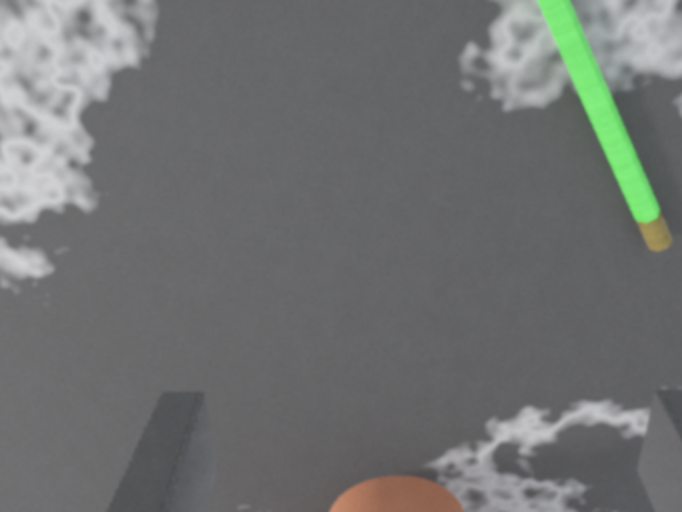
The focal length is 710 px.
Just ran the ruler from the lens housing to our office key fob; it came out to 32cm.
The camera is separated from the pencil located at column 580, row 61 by 20cm.
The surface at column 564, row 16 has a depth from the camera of 20cm.
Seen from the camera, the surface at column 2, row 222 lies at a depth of 25cm.
